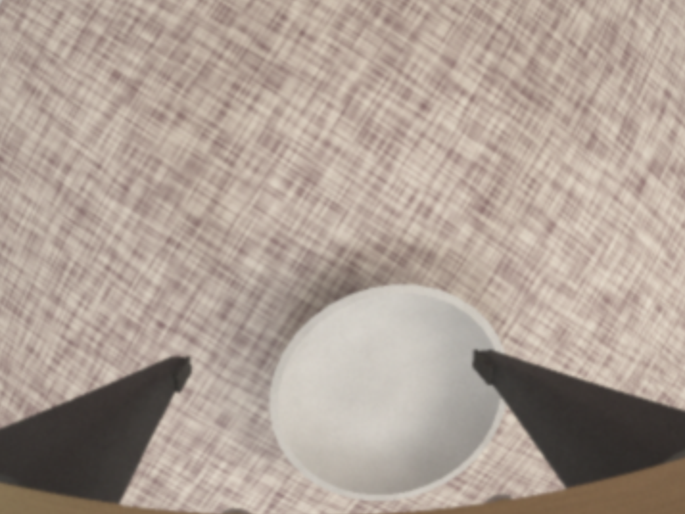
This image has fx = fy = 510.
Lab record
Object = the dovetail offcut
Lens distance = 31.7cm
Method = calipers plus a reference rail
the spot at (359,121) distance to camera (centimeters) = 18.5
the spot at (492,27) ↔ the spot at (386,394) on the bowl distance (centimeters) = 15
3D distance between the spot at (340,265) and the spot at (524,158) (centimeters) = 8.4
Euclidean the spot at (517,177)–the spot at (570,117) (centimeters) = 3.5
